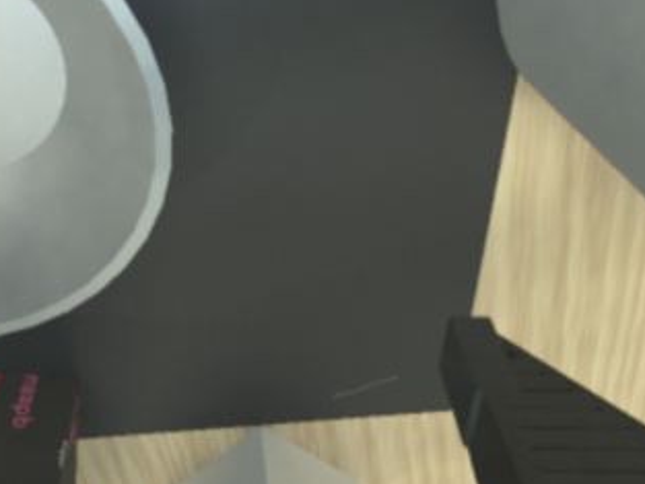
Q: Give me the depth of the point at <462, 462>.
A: That's 26.9 cm.
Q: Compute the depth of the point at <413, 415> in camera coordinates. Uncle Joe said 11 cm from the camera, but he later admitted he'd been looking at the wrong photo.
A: About 24.8 cm.
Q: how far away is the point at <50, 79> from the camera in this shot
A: About 14.5 cm.
